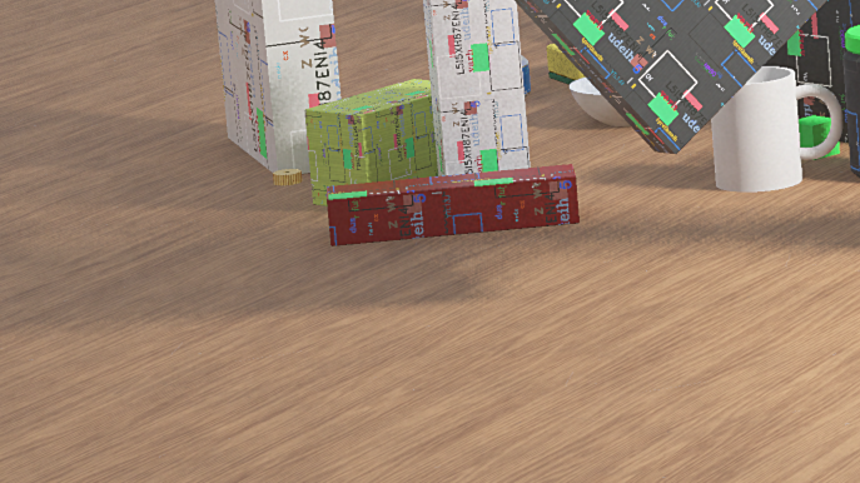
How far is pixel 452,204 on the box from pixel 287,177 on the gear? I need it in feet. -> 0.9 ft
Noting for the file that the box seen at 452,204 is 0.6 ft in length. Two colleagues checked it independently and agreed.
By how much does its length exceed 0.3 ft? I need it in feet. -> 0.3 ft
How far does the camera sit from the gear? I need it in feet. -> 10.2 ft
